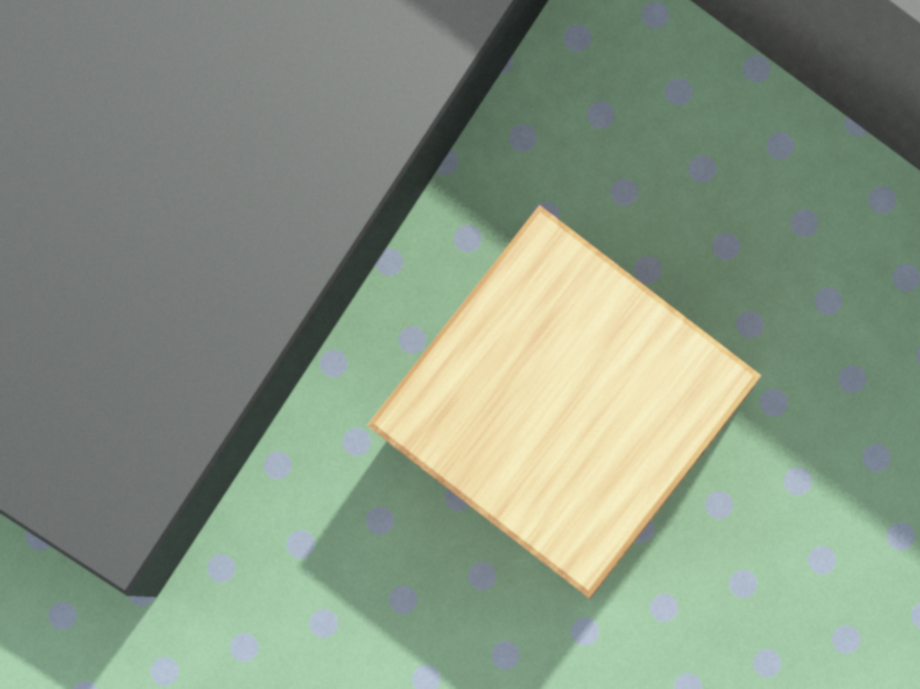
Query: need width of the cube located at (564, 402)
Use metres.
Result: 0.055
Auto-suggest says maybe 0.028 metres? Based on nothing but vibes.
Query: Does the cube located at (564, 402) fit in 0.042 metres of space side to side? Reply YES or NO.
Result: NO.
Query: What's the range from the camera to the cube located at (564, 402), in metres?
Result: 0.608
